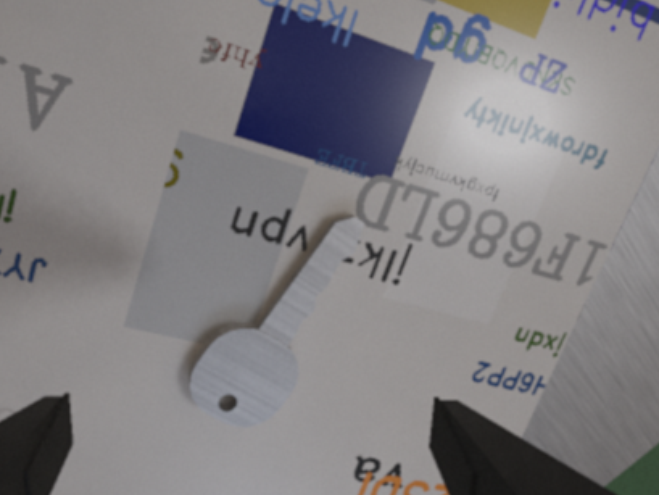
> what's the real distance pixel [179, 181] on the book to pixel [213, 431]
54 mm
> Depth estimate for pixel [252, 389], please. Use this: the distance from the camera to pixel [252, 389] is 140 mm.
140 mm
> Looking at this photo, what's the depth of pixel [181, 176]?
127 mm
